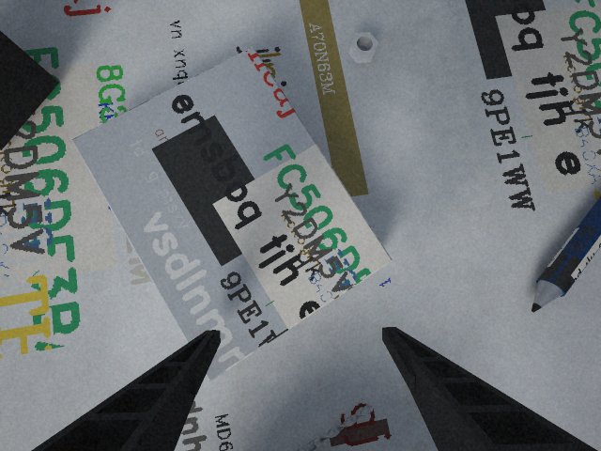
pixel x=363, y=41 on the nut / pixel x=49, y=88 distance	15.9 centimetres
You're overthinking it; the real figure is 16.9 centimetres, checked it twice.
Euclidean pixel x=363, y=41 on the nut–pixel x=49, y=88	16.9 centimetres
